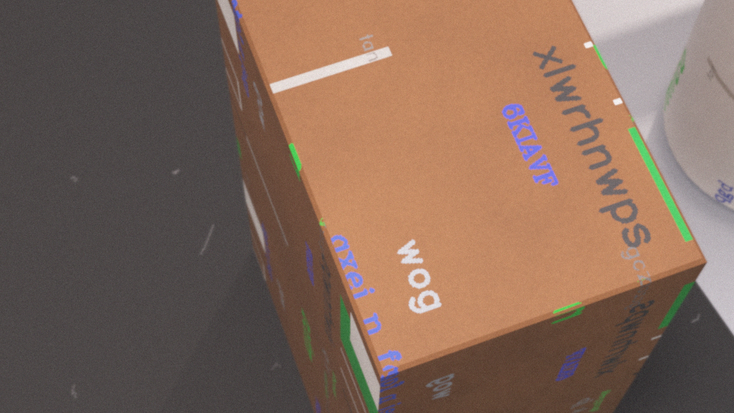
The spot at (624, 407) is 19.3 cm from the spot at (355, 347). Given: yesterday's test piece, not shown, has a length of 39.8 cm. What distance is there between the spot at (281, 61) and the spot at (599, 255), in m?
0.081
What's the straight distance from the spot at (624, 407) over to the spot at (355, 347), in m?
0.193
